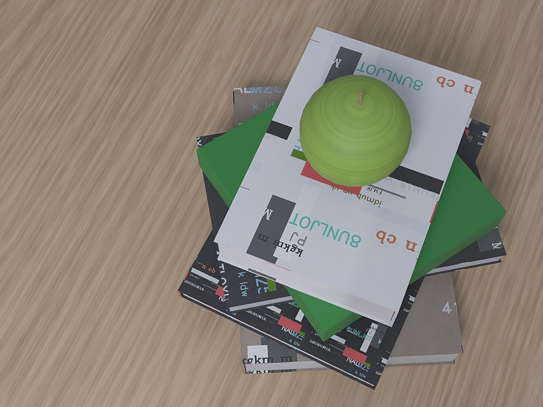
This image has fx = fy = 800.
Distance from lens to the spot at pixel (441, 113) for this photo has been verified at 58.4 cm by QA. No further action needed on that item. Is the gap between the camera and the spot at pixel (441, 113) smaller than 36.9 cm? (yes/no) No.
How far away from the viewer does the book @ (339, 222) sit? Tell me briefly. The book @ (339, 222) sits 54.9 cm from the camera.
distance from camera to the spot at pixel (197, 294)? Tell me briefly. The depth of the spot at pixel (197, 294) is 61.2 cm.
